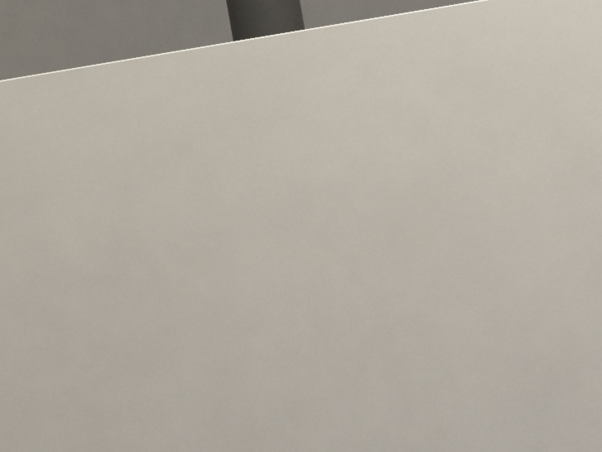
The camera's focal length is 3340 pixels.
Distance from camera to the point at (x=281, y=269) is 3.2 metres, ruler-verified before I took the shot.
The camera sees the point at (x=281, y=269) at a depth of 3.2 metres.
